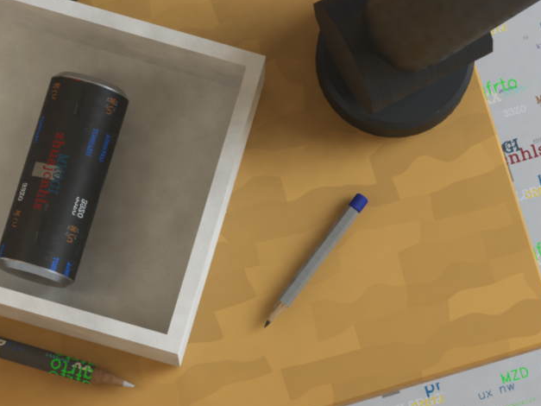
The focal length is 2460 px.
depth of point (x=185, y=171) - 1.6 m
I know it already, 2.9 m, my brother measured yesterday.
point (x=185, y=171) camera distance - 2.9 m
